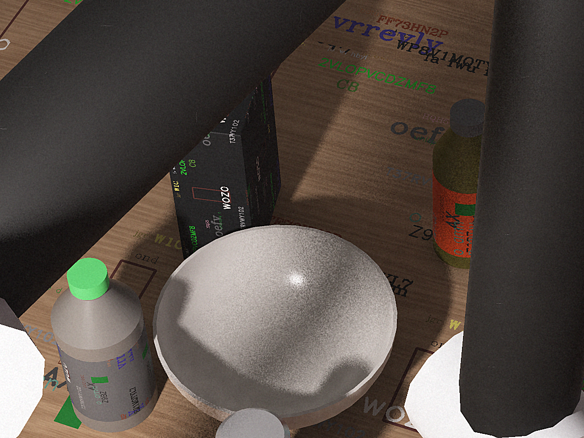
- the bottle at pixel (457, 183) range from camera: 145.5 centimetres
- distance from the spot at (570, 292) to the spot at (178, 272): 44.2 centimetres
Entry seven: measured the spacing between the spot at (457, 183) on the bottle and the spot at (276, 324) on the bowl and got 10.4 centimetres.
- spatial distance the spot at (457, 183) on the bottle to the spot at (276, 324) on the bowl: 10.4 centimetres
